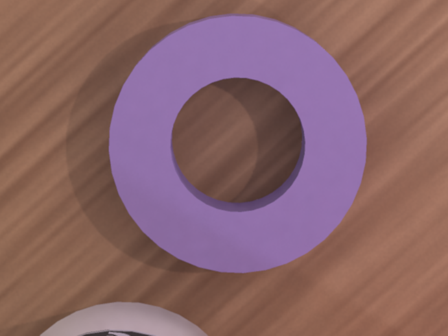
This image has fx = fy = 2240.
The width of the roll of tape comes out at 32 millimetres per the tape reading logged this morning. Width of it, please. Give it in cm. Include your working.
Physical span = 3.2 cm (from the question)
Answer: 3.2 cm
